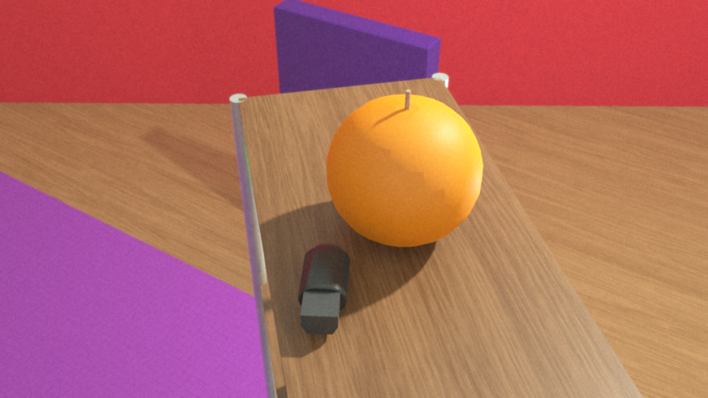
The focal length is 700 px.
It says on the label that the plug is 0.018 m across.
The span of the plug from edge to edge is 0.018 m.
